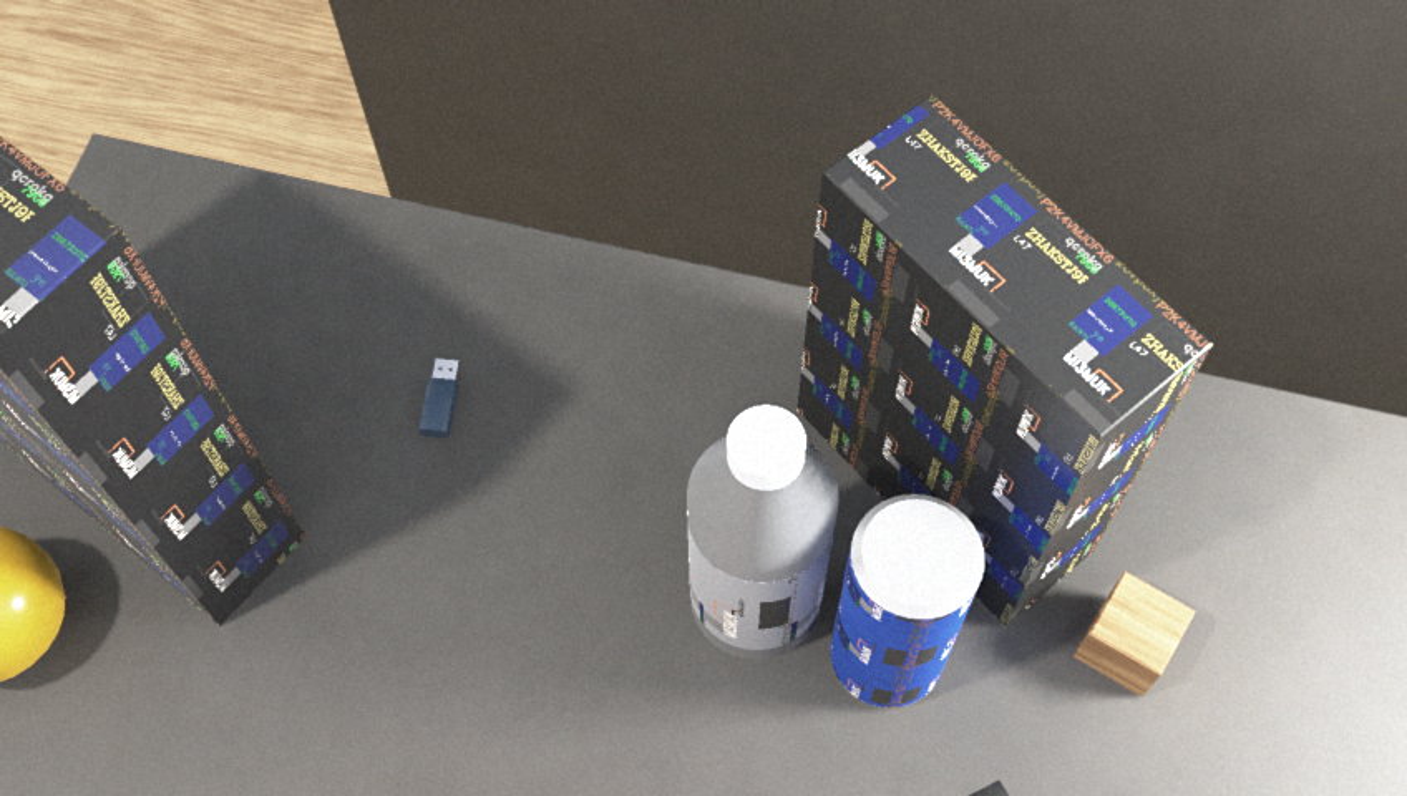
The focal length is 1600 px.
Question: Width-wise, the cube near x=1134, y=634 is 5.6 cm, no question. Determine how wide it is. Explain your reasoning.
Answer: True size ≈ 5.6 cm (given)
No estimate is needed, so the answer is 5.6 cm.
